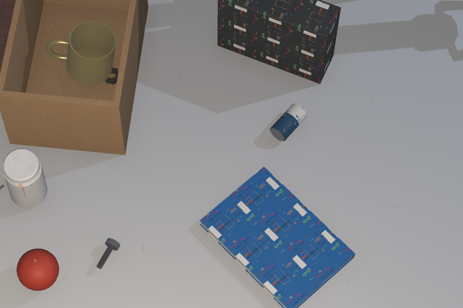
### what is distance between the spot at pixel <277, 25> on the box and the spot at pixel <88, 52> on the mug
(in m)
0.35 m

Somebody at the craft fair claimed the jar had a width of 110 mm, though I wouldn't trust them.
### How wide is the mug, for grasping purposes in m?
0.1 m

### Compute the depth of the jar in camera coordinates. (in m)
2.1 m

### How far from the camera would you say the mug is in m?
2.31 m

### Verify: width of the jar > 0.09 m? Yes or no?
no

